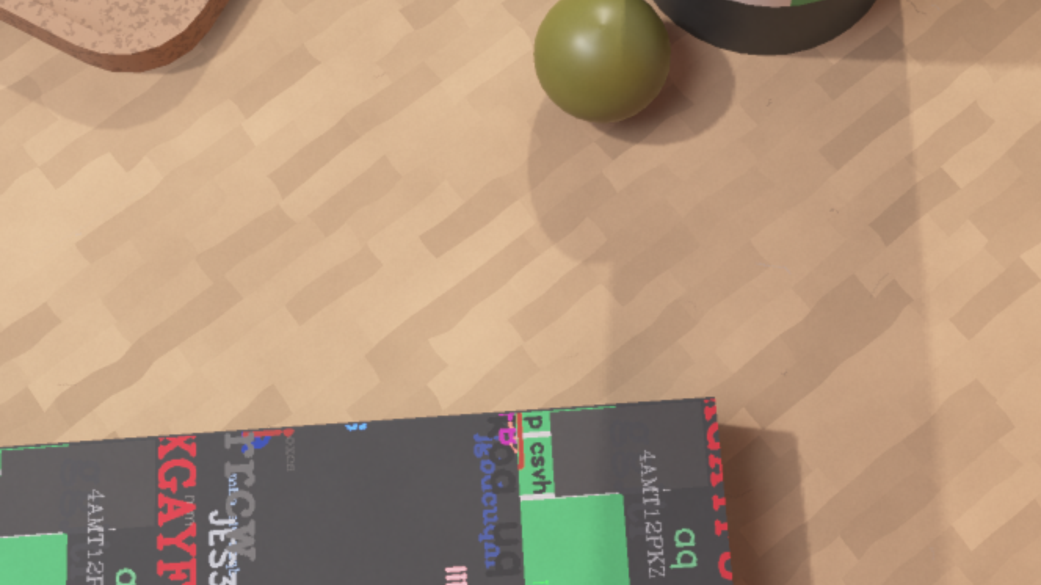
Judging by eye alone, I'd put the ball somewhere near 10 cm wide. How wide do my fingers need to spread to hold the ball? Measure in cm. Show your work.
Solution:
Depth ~ 65.7 cm
Edge pixels: (553, 5), (650, 102)
Size in pixels = sqrt((650 - 553)**2 + (102 - 5)**2) = 137 px
Focal length ~ 2140 px
Physical size = depth * size in pixels / focal length = 65.7 * 137 / 2140 = 4.2 cm
